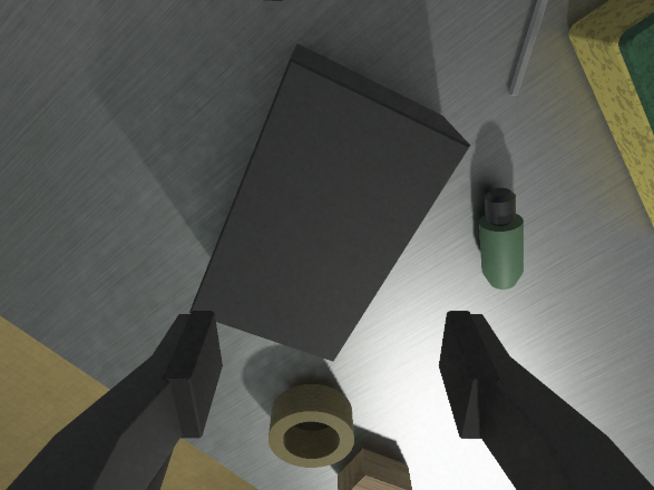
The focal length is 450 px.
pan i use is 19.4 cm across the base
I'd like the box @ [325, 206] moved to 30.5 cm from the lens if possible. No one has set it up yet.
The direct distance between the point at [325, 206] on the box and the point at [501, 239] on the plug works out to 8.3 cm.
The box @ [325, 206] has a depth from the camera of 15.7 cm.
